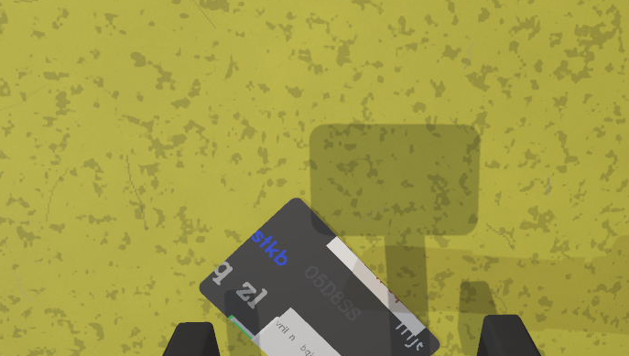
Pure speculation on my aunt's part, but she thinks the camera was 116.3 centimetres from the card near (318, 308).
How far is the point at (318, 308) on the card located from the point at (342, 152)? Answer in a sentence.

Going straight from the point at (318, 308) on the card to the point at (342, 152) covers 6.3 centimetres.

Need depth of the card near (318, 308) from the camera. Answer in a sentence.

Measured from the camera, the card near (318, 308) is 16.4 centimetres away.

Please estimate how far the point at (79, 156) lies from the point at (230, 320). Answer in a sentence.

Between the point at (79, 156) and the point at (230, 320), the distance is 8.4 centimetres.

